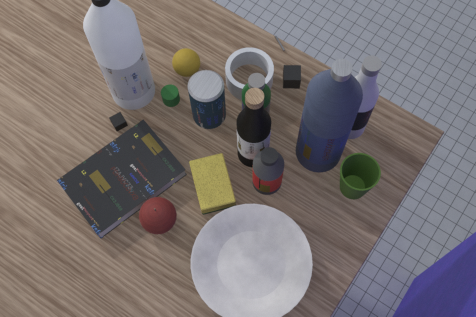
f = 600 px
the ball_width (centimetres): 5.5
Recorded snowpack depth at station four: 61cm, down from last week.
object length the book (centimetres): 19.6
